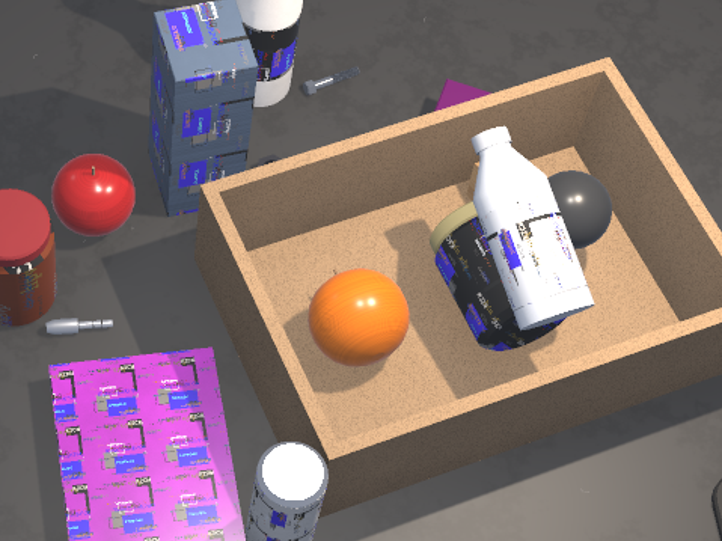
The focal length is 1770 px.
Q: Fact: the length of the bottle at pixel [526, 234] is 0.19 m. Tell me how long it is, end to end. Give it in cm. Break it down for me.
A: True span = 19.0 cm, as given
There's nothing to calculate: the length is 19.0 cm.
